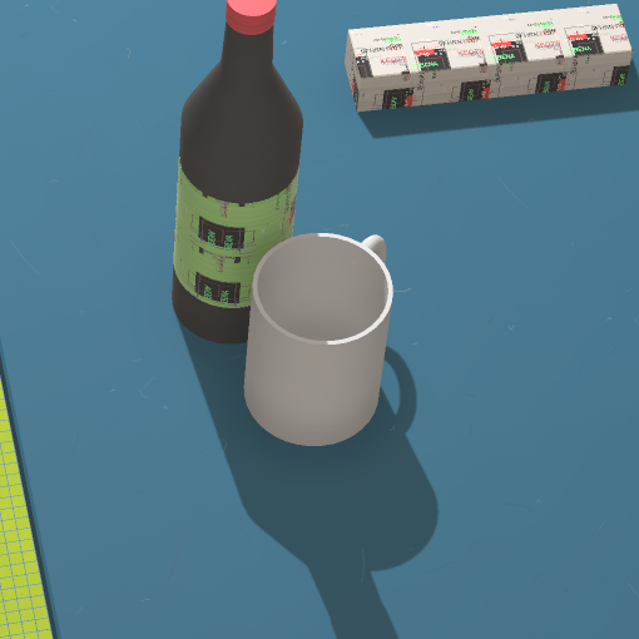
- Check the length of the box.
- ~0.2 m.
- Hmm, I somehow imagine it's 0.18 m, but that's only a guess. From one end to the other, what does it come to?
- ~0.2 m.
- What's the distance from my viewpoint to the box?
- ~2.34 m.
